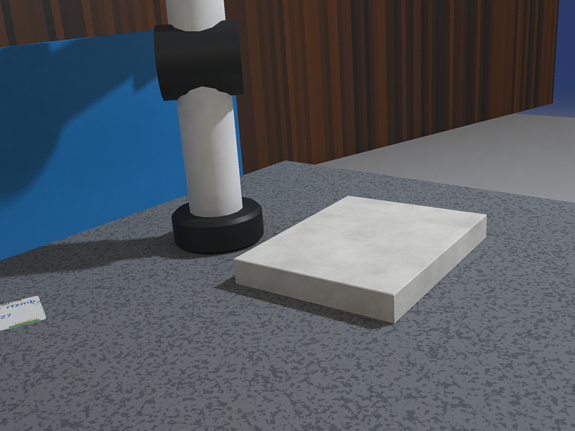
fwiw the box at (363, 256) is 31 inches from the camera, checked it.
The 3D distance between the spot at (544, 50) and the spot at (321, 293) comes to 260.2 inches.
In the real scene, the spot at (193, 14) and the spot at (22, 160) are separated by 17.7 inches, point to point.
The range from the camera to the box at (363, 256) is 31 inches.
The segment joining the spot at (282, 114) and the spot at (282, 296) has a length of 164.7 inches.
